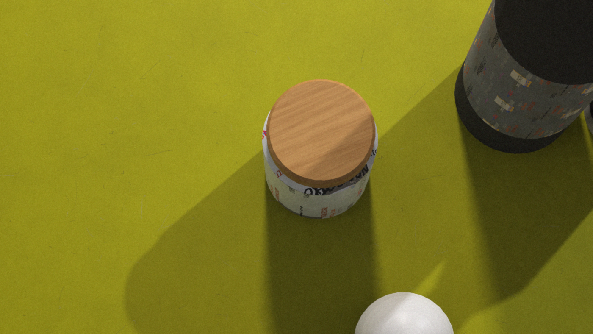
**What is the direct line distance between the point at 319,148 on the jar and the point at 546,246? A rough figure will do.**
They're about 0.2 meters apart.

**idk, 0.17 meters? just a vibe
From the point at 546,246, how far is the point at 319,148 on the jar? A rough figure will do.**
~0.2 meters

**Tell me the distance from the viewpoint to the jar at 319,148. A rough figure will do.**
Close to 0.66 meters.

